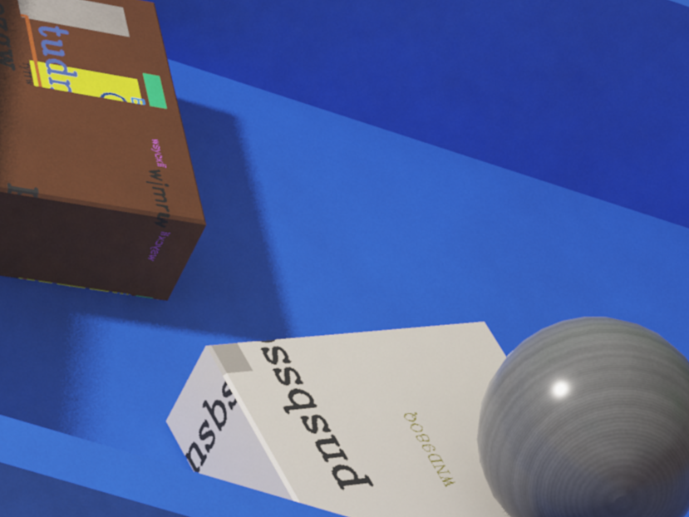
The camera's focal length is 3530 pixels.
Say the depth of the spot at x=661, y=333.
Maybe 976mm.
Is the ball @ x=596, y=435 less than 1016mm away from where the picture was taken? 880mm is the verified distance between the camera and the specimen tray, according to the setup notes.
Yes
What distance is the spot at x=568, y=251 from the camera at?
Close to 986mm.
